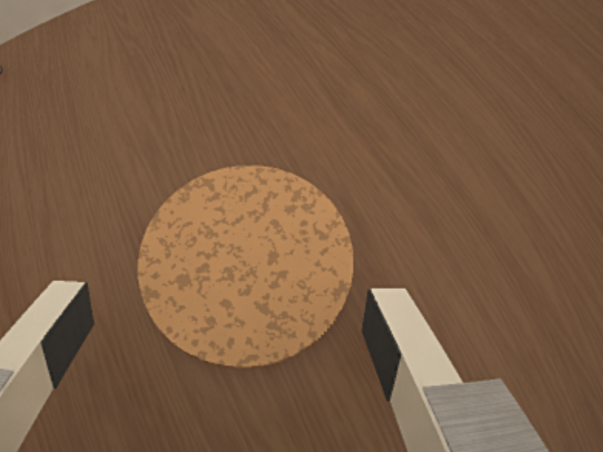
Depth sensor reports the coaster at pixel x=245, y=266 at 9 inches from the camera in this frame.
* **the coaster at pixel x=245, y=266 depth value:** 9 inches.
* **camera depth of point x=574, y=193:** 10 inches.
